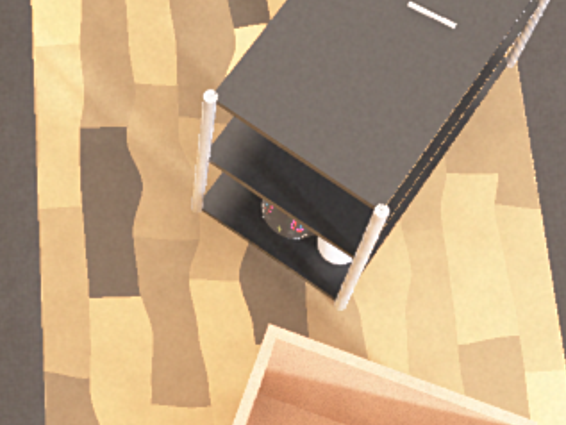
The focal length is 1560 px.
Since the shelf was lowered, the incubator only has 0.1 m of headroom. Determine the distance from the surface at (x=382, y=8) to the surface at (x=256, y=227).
0.33 m
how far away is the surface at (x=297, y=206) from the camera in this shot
1.56 m
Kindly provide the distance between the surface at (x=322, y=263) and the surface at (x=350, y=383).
0.23 m
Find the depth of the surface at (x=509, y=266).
1.72 m
